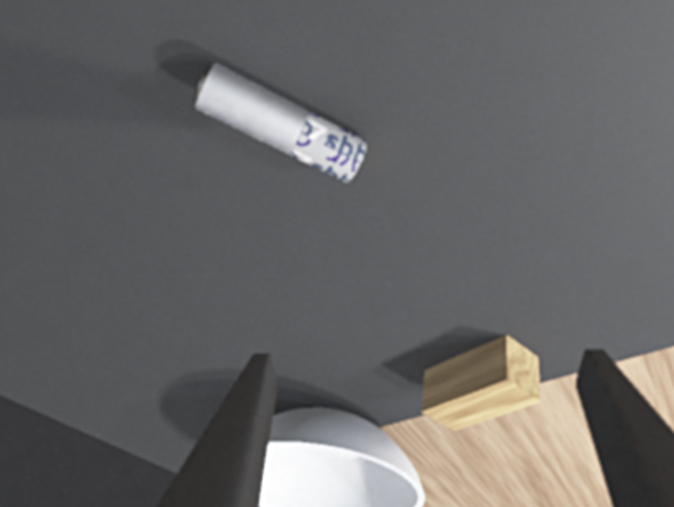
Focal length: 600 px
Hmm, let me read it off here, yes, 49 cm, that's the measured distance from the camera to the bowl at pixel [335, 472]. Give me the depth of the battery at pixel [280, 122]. It's 23.1 cm away.
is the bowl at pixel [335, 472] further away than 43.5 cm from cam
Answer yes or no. yes
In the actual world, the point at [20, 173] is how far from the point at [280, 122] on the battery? 14.6 cm
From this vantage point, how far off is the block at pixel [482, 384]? 33 cm.
